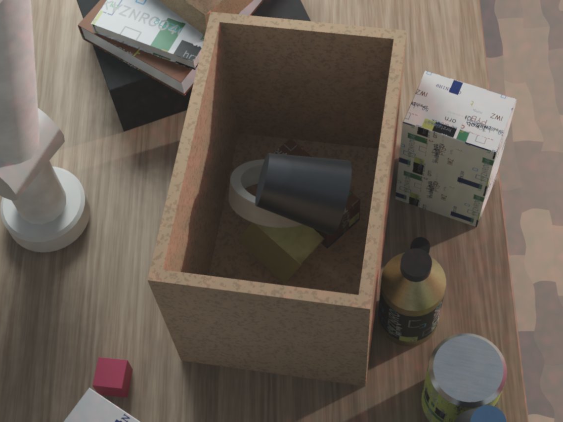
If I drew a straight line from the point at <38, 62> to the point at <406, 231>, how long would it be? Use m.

0.513m

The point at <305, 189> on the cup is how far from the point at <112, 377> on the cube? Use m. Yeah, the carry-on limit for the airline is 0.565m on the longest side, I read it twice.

0.289m

